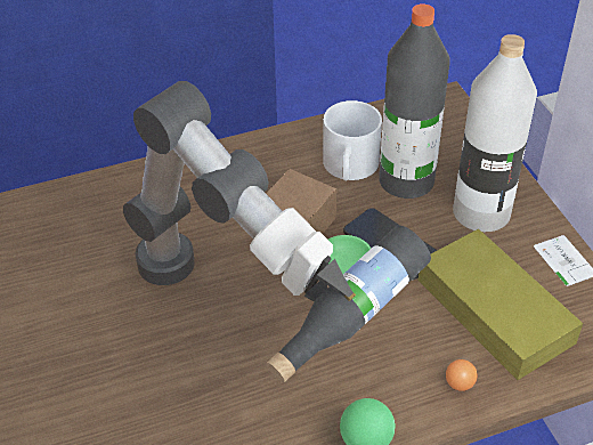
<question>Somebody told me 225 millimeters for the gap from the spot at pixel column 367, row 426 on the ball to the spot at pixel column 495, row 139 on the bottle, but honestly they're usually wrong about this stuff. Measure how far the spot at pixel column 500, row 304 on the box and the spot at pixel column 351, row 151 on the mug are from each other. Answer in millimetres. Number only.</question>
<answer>347</answer>
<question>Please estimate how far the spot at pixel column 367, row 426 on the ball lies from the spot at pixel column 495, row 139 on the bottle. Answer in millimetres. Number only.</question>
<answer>435</answer>
